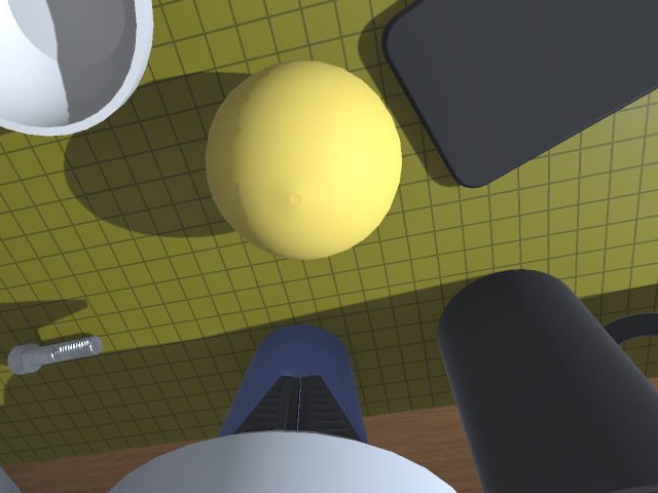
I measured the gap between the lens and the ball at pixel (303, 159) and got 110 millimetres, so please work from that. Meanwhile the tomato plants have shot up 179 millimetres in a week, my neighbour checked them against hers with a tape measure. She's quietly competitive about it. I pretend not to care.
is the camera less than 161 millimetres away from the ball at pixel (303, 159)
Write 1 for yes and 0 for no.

1

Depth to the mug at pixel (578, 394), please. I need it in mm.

129

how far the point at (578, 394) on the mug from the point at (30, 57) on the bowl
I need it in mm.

206

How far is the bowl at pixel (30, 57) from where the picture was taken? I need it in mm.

150

